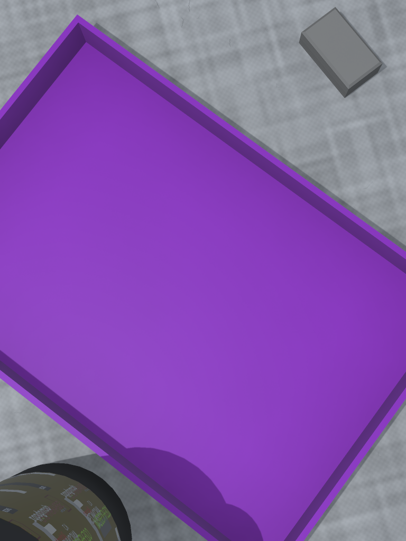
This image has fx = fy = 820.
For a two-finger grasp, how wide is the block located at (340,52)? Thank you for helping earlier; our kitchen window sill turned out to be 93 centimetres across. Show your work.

Depth ≈ 42.4 cm
Endpoints: (320, 68), (359, 35)
Size in pixels = √((359 - 320)² + (68 - 35)²) = 51 px
Actual size = depth · size in pixels / focal length = 42.4 · 51 / 820 = 2.6 cm
